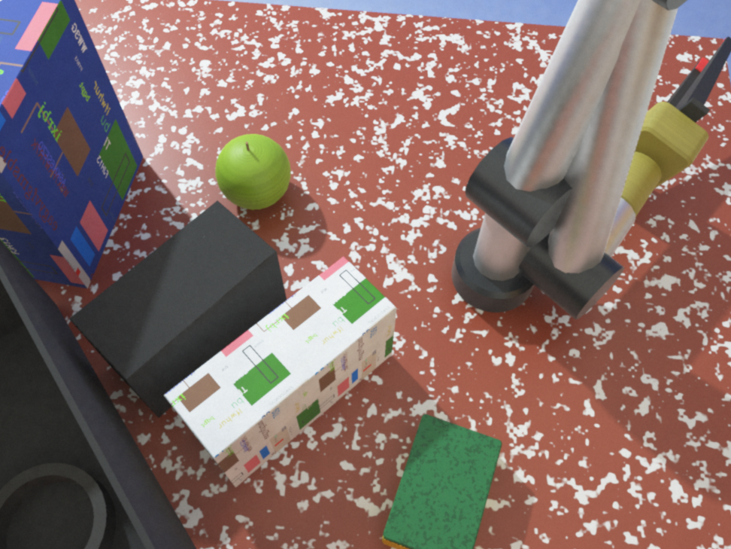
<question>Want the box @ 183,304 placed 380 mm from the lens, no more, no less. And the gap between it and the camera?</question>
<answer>529 mm.</answer>
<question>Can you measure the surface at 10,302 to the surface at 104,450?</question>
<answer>247 mm.</answer>
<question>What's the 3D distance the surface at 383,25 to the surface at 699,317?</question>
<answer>463 mm.</answer>
